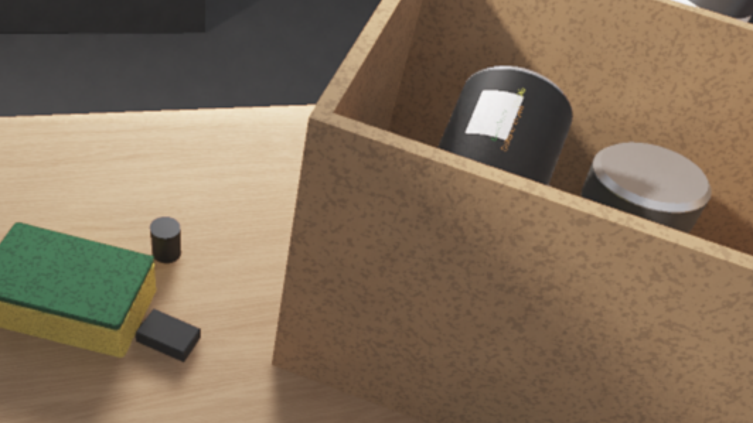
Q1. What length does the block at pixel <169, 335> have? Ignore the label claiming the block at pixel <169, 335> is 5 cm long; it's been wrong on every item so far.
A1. About 4.2 cm.

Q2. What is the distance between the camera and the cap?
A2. About 51.8 cm.

